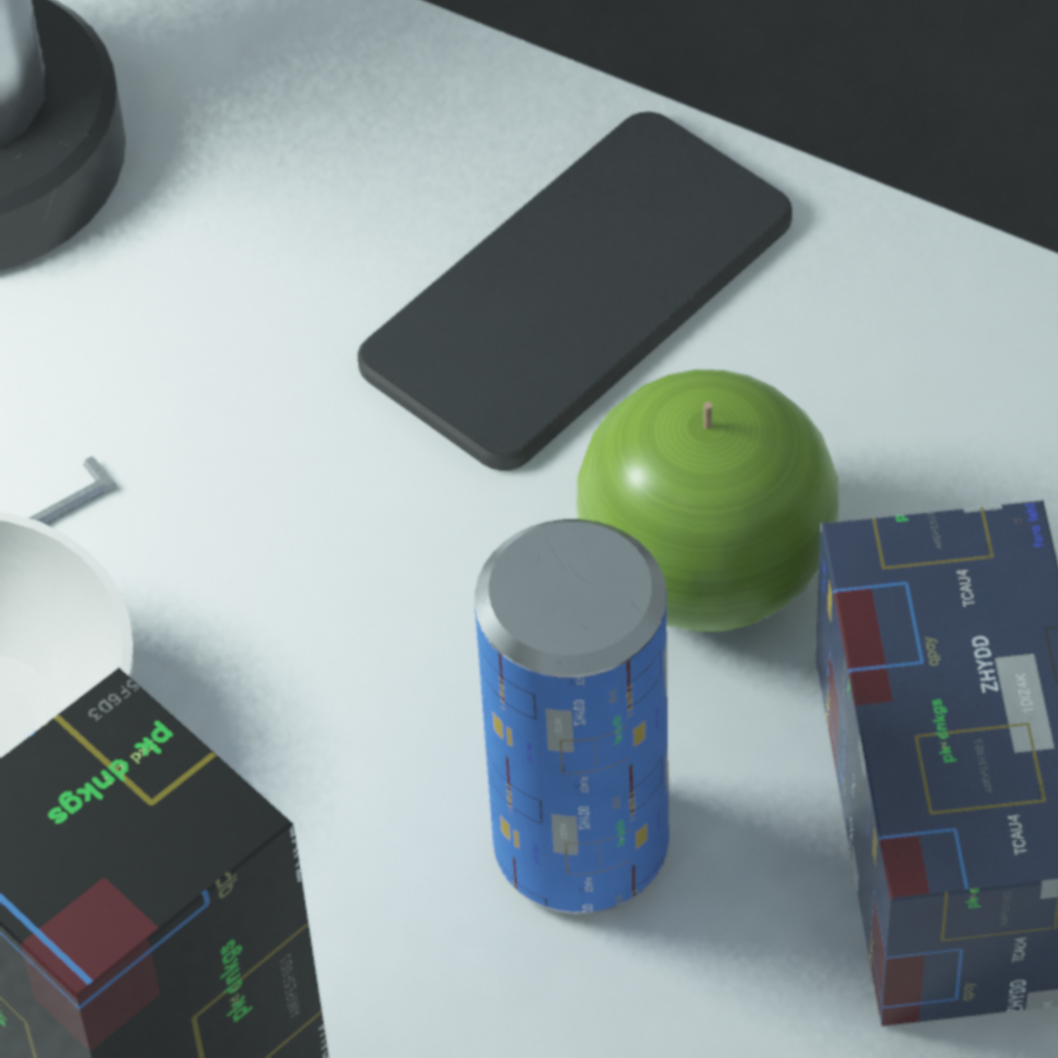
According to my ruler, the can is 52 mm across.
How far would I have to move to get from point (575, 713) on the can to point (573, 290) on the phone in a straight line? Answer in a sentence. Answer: The segment joining point (575, 713) on the can and point (573, 290) on the phone has a length of 260 mm.
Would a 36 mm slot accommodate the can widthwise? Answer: No
